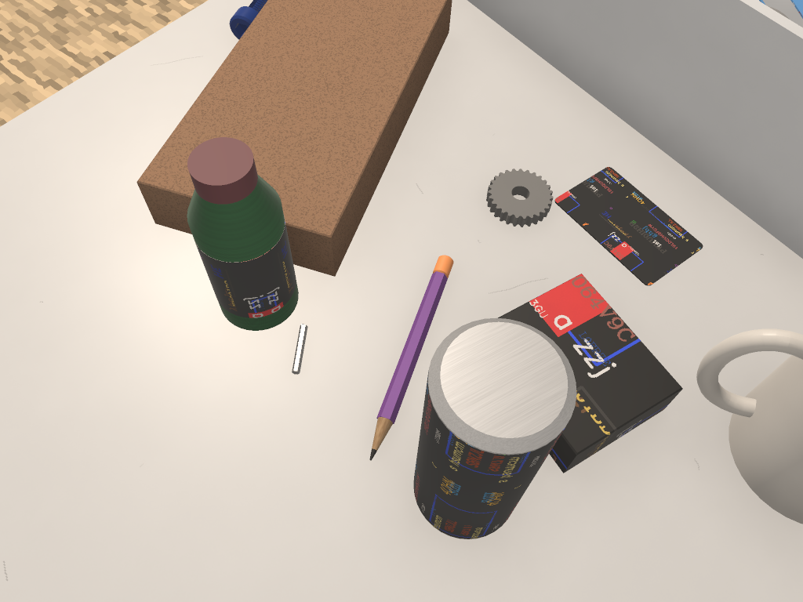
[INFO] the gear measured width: 0.04 m
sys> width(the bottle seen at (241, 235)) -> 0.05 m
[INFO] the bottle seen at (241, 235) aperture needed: 0.05 m
